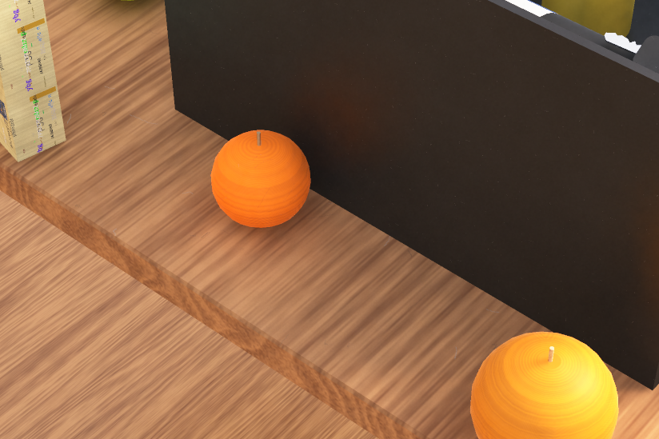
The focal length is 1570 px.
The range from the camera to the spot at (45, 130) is 107.9 cm.
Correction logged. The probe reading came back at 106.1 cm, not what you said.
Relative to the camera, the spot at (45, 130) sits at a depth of 106.1 cm.
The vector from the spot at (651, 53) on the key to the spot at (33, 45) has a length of 39.6 cm.
